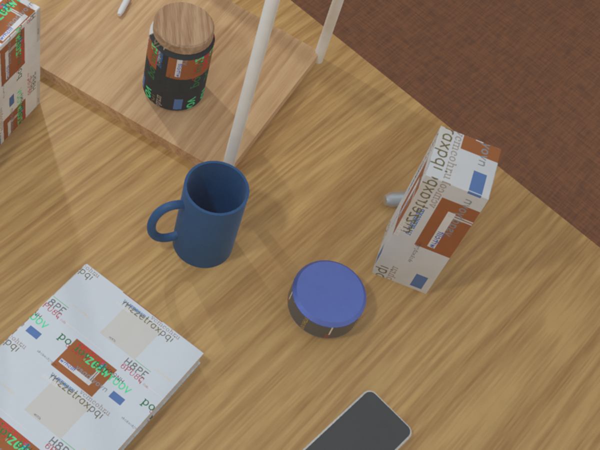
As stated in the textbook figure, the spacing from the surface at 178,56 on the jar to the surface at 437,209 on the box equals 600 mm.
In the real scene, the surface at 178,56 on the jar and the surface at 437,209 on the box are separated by 600 mm, point to point.
